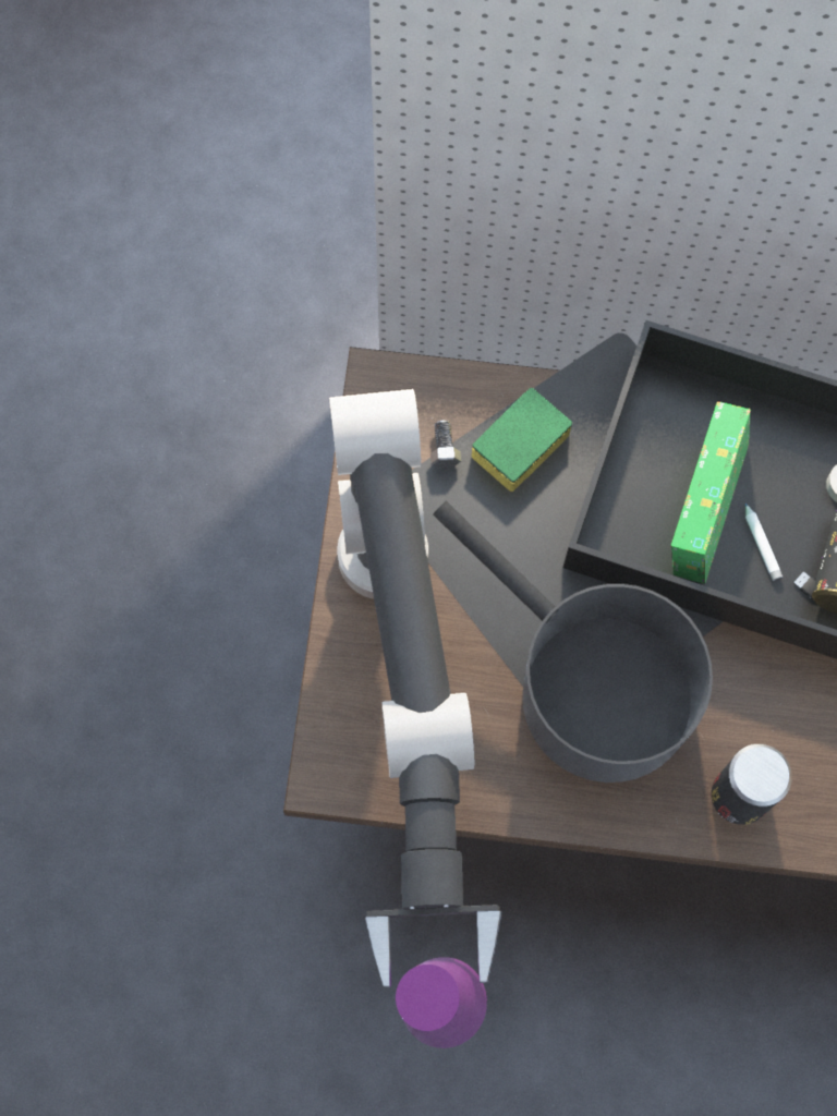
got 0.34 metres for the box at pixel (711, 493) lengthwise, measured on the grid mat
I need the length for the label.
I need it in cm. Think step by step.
True span ≈ 34.0 cm (your figure)
There's nothing to calculate: the length is 34.0 cm.
